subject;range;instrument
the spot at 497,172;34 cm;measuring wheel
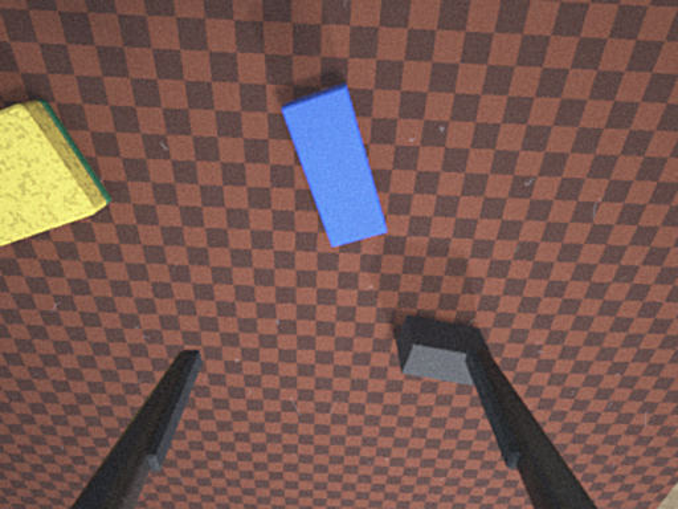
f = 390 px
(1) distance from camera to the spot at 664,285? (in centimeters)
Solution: 39.6 cm
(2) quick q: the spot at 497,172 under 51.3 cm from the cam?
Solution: yep
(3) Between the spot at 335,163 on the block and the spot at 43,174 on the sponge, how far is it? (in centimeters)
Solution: 23.4 cm
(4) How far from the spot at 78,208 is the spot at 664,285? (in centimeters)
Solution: 55.5 cm
